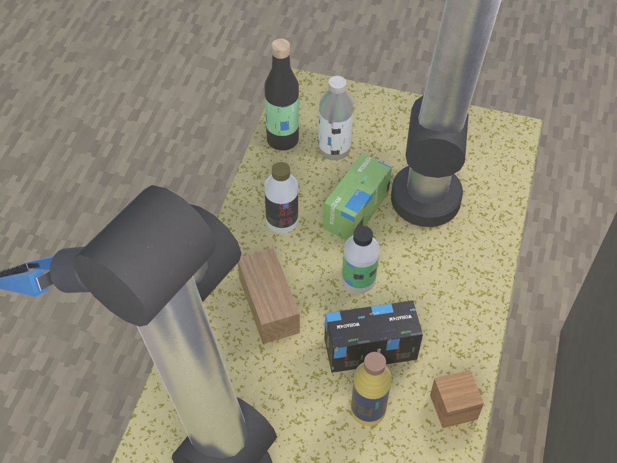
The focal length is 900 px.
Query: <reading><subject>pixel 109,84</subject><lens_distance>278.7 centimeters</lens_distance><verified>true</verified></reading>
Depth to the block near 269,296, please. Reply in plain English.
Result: The camera is separated from the block near 269,296 by 140.8 centimeters.
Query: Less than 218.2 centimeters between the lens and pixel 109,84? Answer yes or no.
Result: No.
